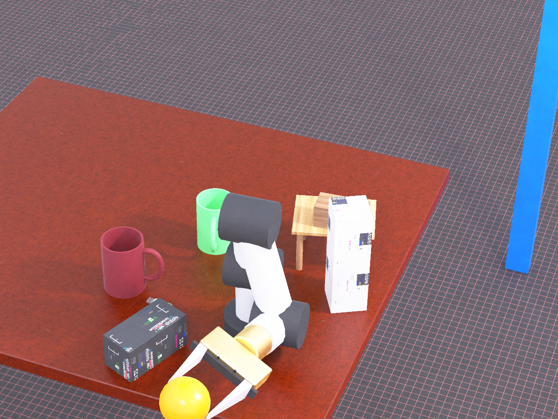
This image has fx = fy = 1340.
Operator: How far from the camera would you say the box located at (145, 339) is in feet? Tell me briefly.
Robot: 7.2 ft.
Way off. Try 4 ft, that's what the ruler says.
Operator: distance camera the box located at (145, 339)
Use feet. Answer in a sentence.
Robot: The camera is 4 ft from the box located at (145, 339).
